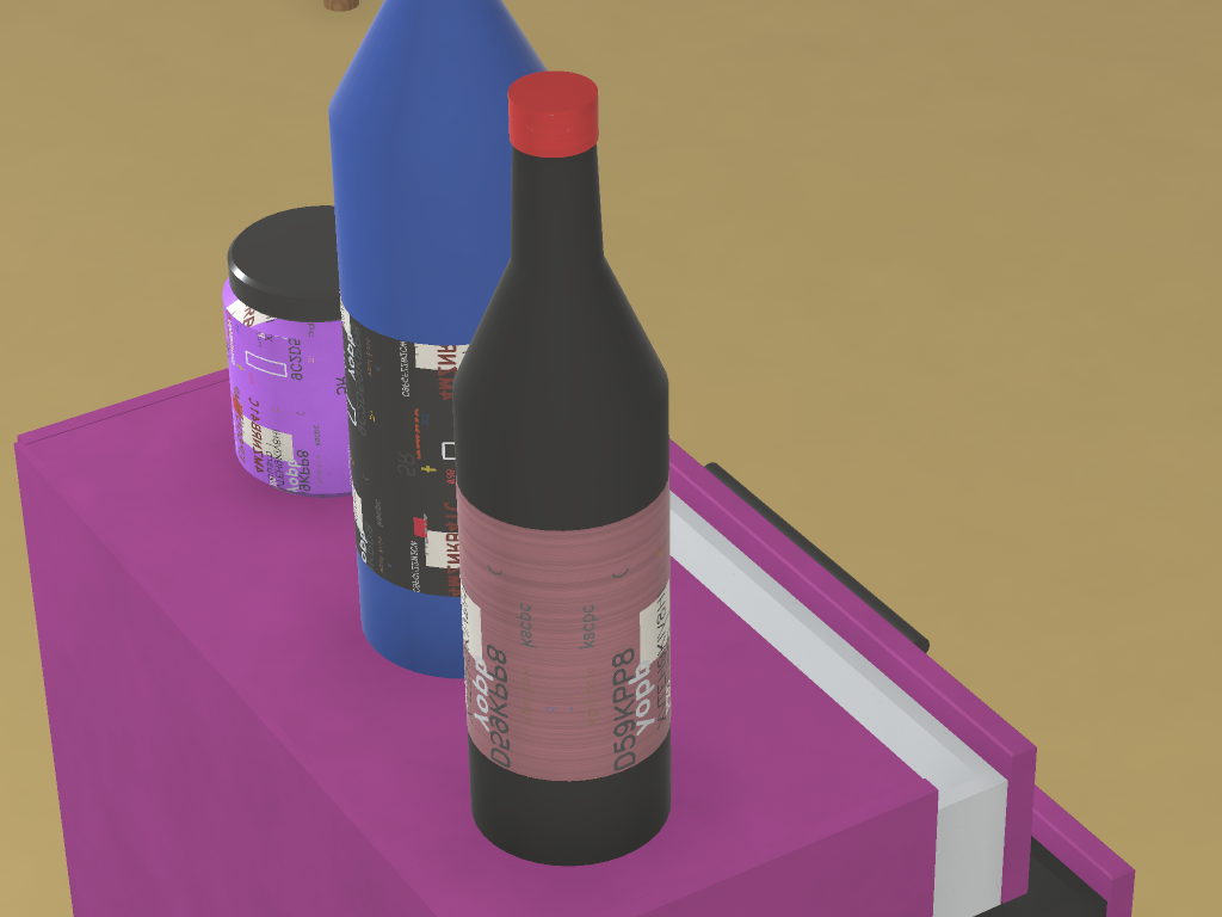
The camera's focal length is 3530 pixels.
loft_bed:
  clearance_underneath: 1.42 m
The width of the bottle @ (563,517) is 0.07 m.
